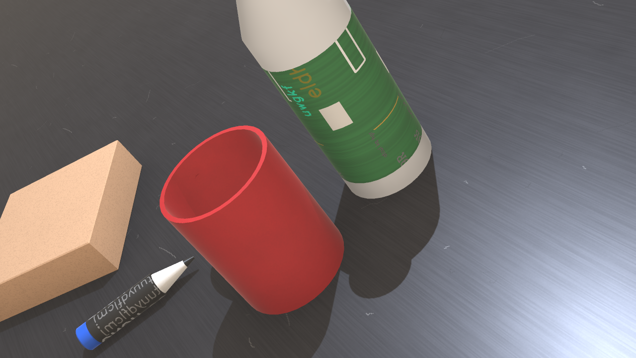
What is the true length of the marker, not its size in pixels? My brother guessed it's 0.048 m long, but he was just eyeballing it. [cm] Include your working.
Depth ≈ 51.8 cm
Endpoints: (80, 342), (194, 256)
Apparent size = √((194 - 80)² + (342 - 256)²) = 143 px
Focal length ≈ 770 px
True size = depth · apparent size / focal length = 51.8 · 143 / 770 = 9.6 cm
